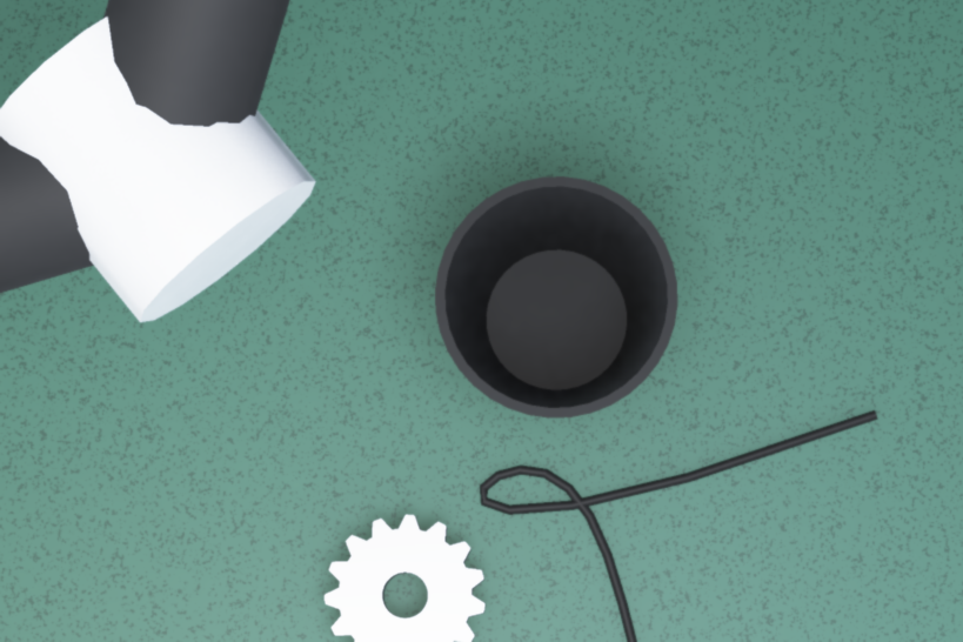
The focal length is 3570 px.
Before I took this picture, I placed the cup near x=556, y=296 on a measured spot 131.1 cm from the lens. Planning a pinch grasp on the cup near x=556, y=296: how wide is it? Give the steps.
Distance: about 131.1 cm (as stated)
Edge pixels: (441, 258), (670, 335)
Span in the image = sqrt((670 - 441)^2 + (335 - 258)^2) = 242 px
Actual span = distance * span in the image / focal length = 131.1 * 242 / 3570 = 8.9 cm
